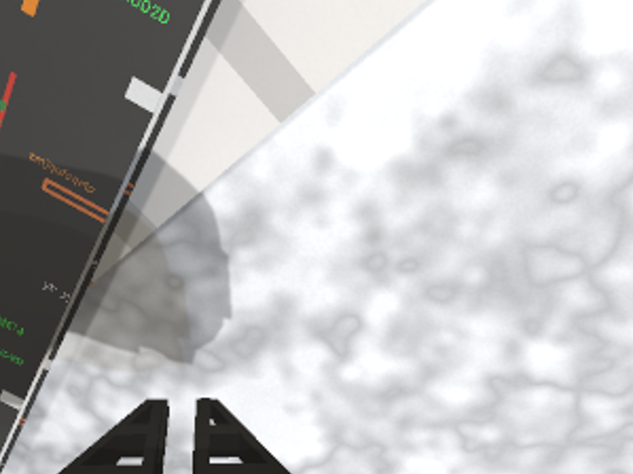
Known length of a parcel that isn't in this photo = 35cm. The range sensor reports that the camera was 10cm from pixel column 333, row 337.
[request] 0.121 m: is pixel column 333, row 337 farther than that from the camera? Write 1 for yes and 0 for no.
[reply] 0
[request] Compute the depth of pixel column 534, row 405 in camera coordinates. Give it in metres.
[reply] 0.105 m
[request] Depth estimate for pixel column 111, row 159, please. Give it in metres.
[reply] 0.071 m
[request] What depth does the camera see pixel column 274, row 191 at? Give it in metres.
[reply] 0.088 m
